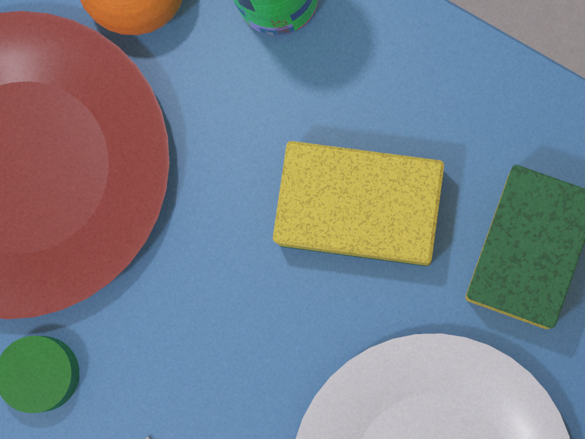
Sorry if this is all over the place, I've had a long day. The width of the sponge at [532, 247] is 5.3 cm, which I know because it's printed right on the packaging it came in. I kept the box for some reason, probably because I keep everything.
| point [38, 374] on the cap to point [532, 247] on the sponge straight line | 29.4 cm. |
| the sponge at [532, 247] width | 5.3 cm. |
